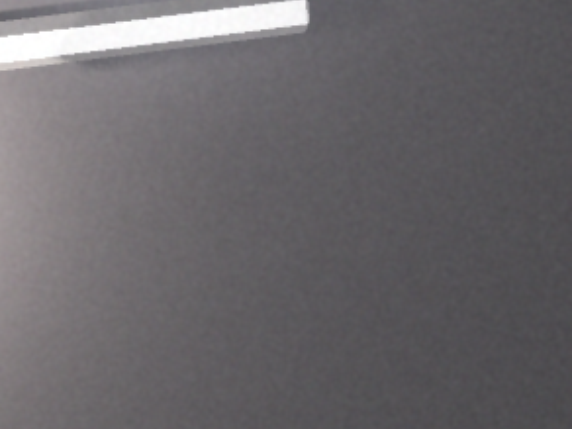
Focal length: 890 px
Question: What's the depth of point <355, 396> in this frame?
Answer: around 19.5 centimetres

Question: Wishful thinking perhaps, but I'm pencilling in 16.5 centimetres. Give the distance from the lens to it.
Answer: around 19.5 centimetres

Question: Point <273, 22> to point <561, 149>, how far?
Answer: around 6.4 centimetres

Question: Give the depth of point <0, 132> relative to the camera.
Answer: around 16.3 centimetres

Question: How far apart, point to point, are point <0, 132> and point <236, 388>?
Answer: around 7.2 centimetres

